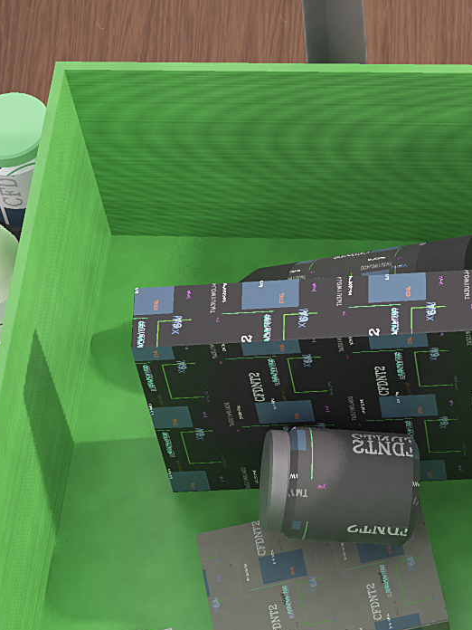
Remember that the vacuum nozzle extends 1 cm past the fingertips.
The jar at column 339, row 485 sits 206 cm from the camera.
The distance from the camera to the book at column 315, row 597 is 211 cm.
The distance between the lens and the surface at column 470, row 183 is 223 cm.
